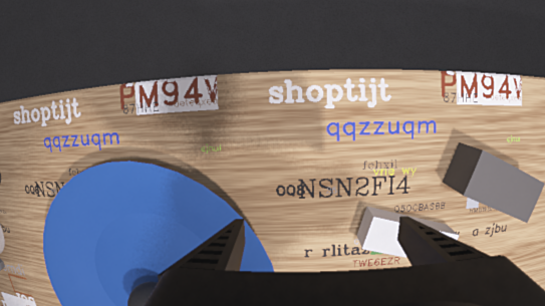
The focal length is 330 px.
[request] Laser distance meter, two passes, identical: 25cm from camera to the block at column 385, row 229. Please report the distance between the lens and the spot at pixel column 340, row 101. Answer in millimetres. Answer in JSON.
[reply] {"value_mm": 261}
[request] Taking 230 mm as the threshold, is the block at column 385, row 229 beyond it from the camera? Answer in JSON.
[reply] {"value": true}
